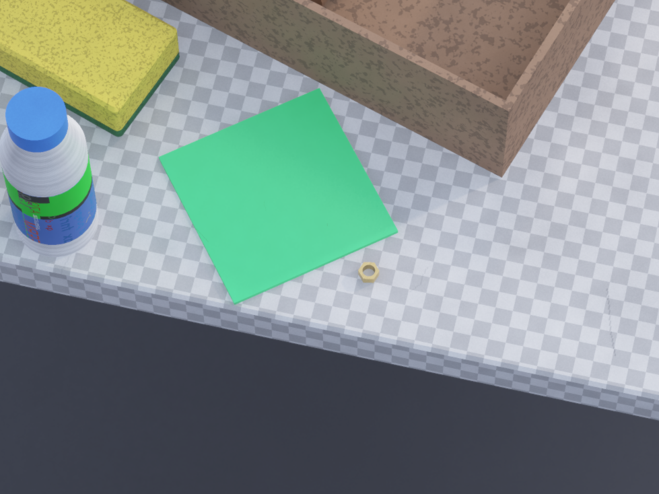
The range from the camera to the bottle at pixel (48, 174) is 5 feet.
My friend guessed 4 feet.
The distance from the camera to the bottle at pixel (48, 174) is 5 feet.
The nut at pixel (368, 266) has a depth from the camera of 5 feet.
